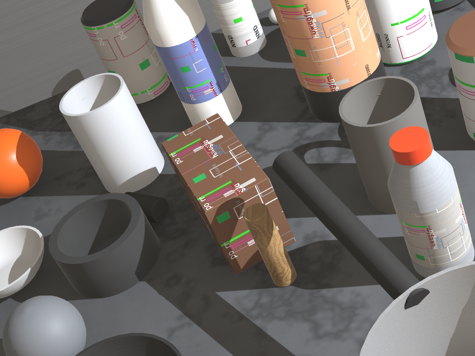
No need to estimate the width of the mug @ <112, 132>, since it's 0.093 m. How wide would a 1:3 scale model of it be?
0.031 m
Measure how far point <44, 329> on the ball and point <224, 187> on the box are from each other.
approx. 0.257 m
